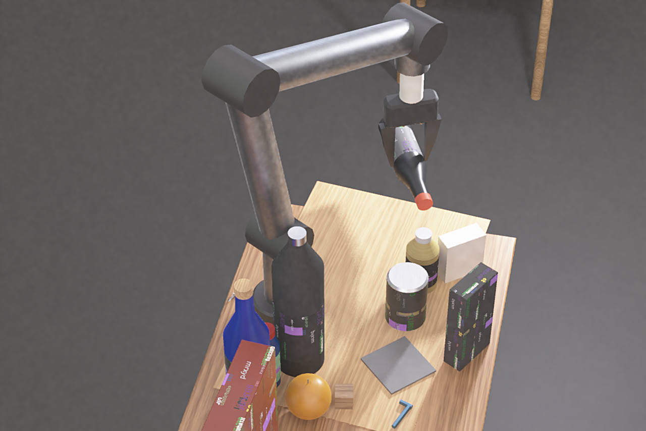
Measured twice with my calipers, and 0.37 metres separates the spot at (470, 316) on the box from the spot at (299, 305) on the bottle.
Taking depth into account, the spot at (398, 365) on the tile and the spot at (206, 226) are 1.55 metres apart.
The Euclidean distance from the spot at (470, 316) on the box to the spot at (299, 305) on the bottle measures 0.37 metres.
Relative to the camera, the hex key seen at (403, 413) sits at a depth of 3.08 metres.
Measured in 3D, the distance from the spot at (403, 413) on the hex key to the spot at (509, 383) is 1.12 metres.
